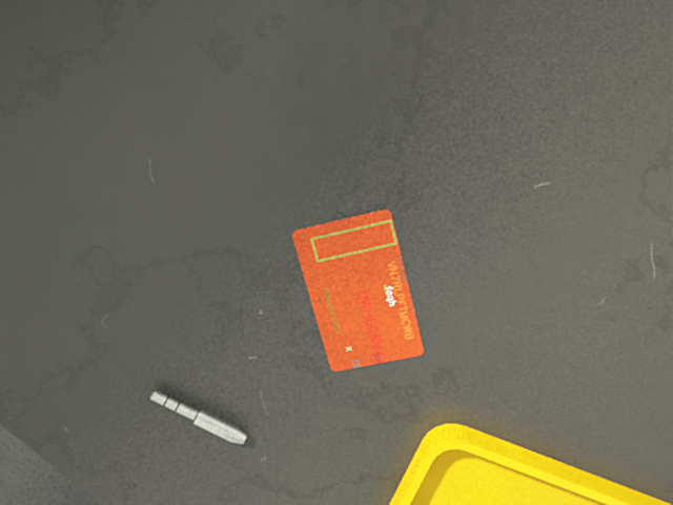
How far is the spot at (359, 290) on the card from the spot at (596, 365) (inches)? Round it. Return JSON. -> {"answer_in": 5}
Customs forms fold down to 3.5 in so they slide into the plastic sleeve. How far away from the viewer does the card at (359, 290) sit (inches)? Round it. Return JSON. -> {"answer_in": 12}
